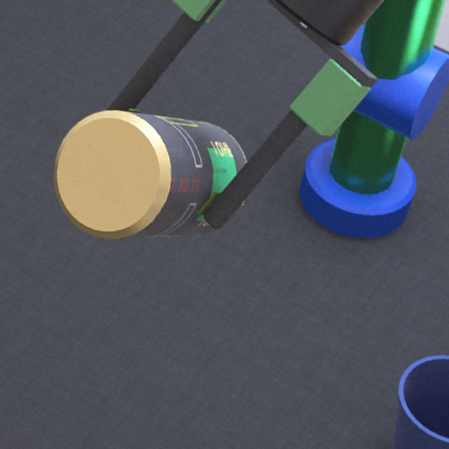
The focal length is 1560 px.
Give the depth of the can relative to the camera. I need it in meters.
0.787 m.
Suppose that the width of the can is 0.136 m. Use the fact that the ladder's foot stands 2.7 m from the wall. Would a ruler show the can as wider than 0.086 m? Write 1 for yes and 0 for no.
1
